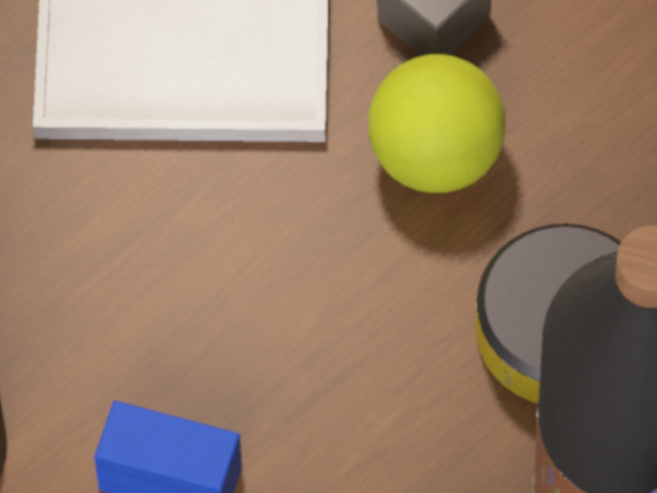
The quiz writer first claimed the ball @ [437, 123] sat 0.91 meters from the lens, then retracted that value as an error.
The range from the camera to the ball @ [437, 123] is 2.3 meters.
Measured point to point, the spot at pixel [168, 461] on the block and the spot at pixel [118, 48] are 0.24 meters apart.
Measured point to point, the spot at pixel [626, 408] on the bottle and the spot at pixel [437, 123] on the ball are 0.3 meters apart.
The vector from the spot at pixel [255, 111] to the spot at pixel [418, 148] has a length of 0.11 meters.
